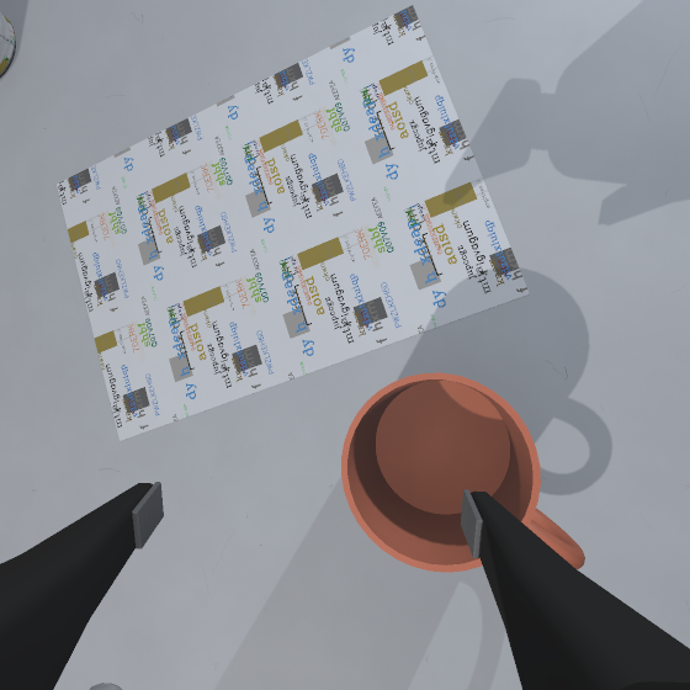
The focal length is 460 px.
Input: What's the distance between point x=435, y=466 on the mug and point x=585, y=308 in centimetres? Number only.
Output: 12.8
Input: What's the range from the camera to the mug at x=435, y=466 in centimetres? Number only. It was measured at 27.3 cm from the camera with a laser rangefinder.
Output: 27.3
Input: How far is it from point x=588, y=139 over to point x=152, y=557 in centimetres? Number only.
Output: 38.7
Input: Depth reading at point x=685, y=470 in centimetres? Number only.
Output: 24.7
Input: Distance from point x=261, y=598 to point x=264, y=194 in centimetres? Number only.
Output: 26.8
